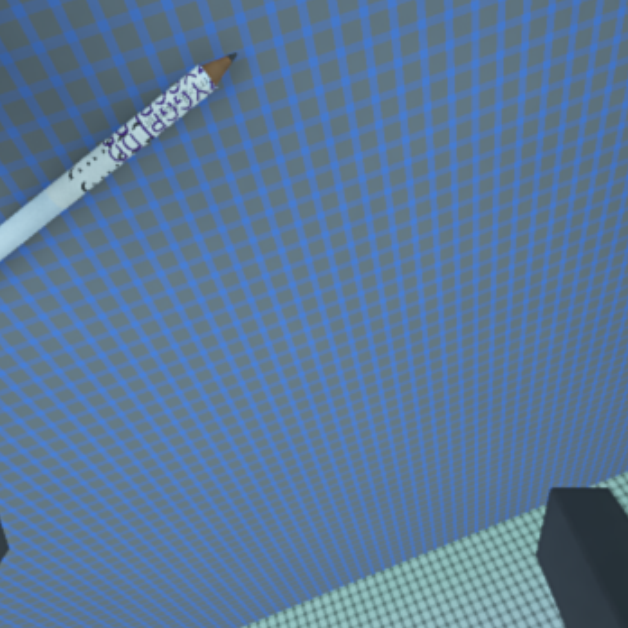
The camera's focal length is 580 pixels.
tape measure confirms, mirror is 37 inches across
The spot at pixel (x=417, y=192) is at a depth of 9.2 inches.
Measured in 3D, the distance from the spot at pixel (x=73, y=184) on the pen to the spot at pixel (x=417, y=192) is 5.1 inches.
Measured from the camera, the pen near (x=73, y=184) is 7.2 inches away.
